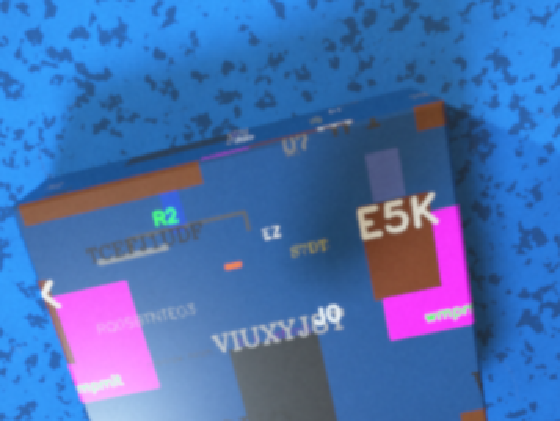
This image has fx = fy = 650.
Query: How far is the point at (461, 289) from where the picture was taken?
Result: 14.5 centimetres
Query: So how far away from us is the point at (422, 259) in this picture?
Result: 14.2 centimetres
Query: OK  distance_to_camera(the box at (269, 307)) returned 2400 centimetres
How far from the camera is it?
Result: Roughly 14.3 centimetres. The 2400 centimetres figure must have the wrong number or unit.
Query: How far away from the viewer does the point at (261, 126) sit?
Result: 15.9 centimetres
